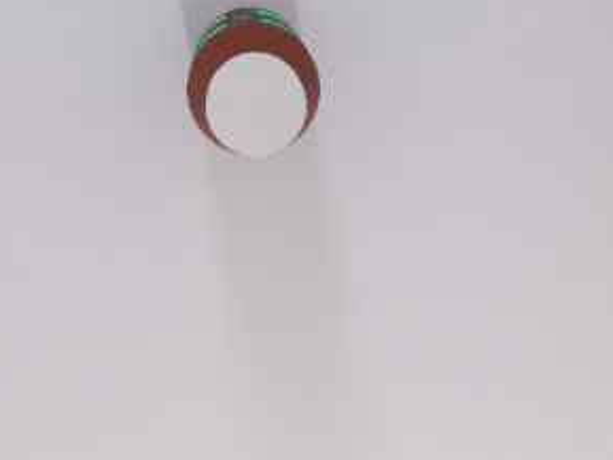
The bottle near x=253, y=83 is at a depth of 13.6 inches.
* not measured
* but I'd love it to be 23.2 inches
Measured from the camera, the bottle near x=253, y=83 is 13.6 inches away.
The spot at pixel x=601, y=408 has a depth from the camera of 20.1 inches.
